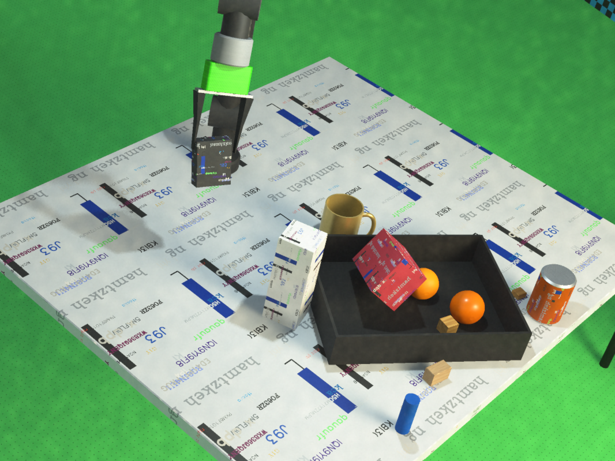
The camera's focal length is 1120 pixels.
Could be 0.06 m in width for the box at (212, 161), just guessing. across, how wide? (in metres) ~0.08 m
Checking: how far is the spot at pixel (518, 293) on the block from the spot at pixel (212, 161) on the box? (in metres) ~0.73 m
